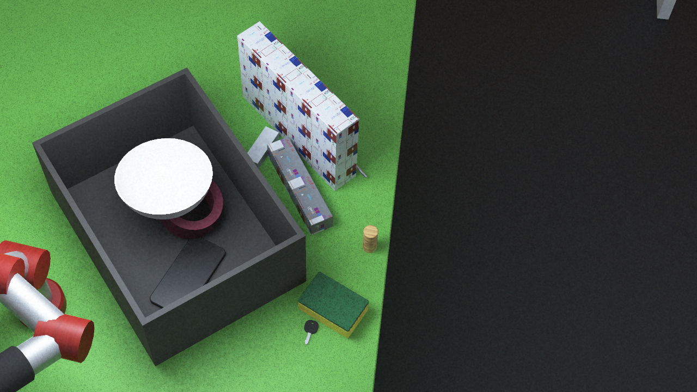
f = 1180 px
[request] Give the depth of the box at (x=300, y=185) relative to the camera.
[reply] approximately 2.13 m
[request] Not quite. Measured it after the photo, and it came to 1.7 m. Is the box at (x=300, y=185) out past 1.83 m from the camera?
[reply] no
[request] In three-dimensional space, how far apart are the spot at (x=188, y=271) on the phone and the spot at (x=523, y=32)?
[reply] approximately 1.15 m
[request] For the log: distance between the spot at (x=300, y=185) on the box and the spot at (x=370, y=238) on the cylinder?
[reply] approximately 0.14 m
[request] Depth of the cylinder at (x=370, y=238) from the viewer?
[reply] approximately 1.64 m
